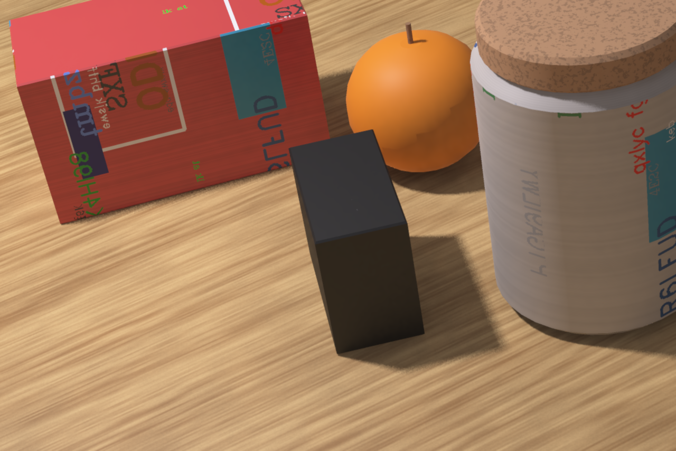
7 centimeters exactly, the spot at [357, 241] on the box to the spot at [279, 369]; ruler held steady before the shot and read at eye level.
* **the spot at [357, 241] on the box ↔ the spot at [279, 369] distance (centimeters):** 7
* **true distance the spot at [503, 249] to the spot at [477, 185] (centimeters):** 11
